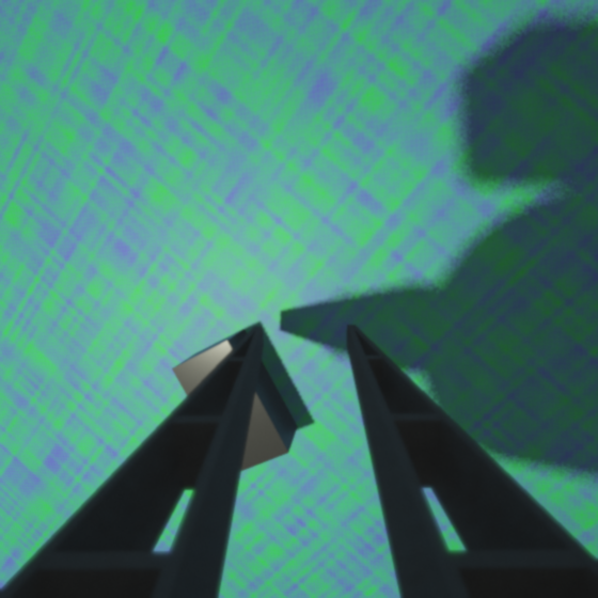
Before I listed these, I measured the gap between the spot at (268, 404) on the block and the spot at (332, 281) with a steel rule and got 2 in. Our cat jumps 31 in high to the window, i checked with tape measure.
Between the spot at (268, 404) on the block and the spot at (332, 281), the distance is 2 in.
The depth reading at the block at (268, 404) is 4.7 in.
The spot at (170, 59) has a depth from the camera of 4.7 in.
